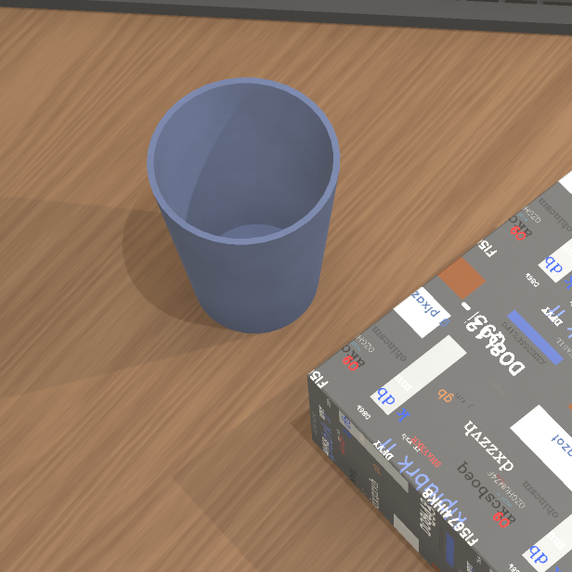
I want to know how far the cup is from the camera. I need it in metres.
1.37 m
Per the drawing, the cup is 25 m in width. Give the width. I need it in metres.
That 25 m doesn't fit this picture. I'd estimate 0.08 m.
